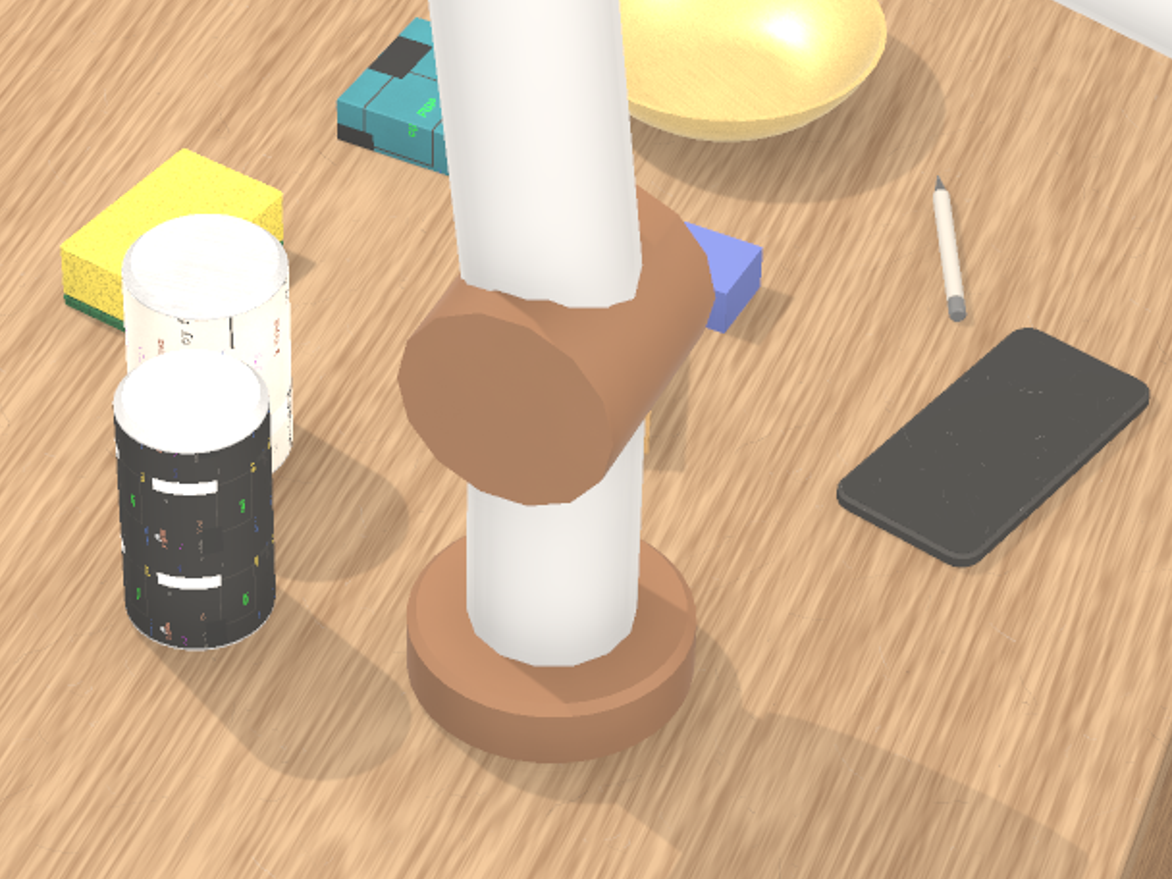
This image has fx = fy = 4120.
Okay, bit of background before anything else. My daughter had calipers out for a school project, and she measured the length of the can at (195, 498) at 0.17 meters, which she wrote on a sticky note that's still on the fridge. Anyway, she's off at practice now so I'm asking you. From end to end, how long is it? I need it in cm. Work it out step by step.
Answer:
True span = 17.0 cm, as given
So the length is 17.0 cm.
